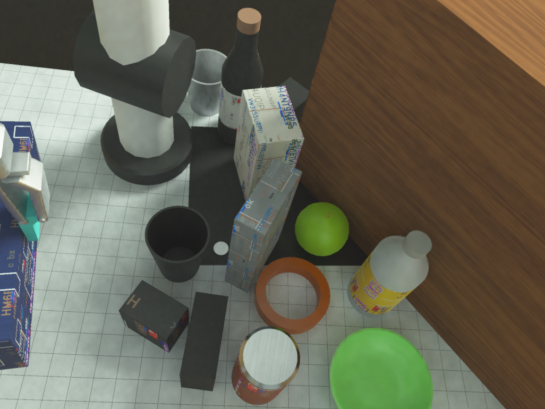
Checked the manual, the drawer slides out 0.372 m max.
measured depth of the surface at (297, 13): 1.047 m.
